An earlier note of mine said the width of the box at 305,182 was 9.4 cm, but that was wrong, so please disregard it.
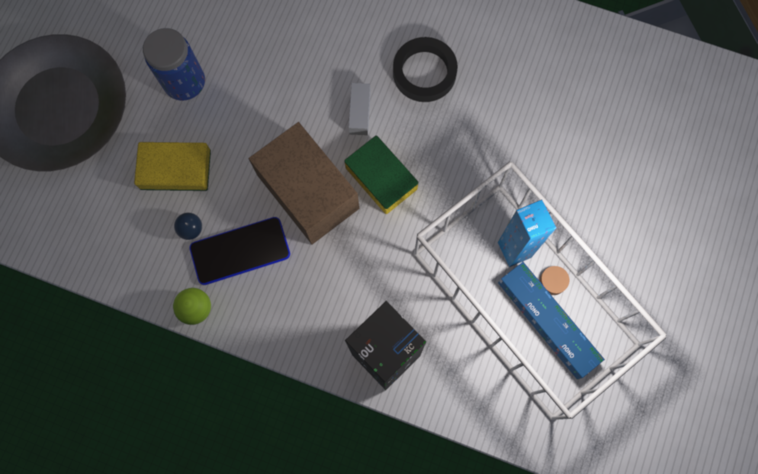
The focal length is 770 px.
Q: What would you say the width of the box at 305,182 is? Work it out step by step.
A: Distance from the camera ≈ 116.4 cm
Opposite edges: (278, 203), (331, 161)
Span in pixels = sqrt((331 - 278)^2 + (203 - 161)^2) = 68 px
Physical span = distance from the camera * span in pixels / focal length = 116.4 * 68 / 770 = 10.3 cm
